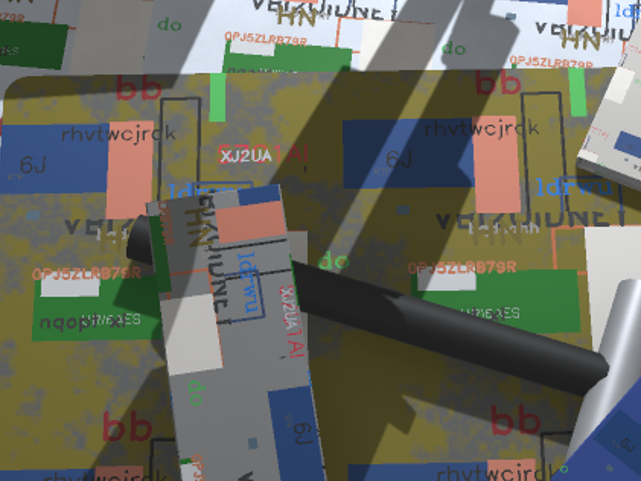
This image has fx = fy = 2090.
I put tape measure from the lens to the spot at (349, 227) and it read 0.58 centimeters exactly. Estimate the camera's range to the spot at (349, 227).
Roughly 114.9 centimeters. The 0.58 centimeters figure must have the wrong number or unit.
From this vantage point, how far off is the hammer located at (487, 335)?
109.2 centimeters
